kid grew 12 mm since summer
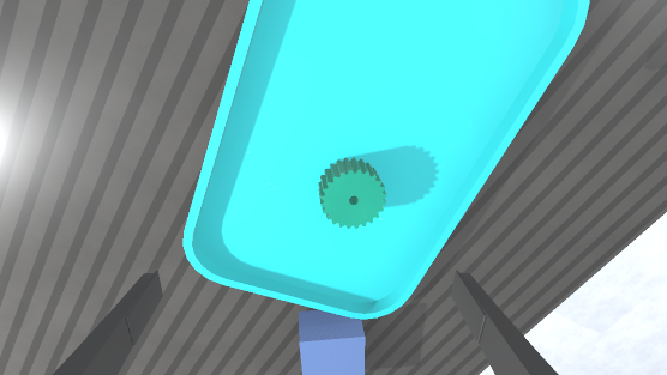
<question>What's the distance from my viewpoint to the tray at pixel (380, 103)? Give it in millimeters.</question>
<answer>approximately 228 mm</answer>
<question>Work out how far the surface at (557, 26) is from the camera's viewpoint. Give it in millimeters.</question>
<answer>approximately 220 mm</answer>
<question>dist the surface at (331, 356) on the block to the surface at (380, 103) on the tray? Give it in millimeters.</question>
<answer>approximately 204 mm</answer>
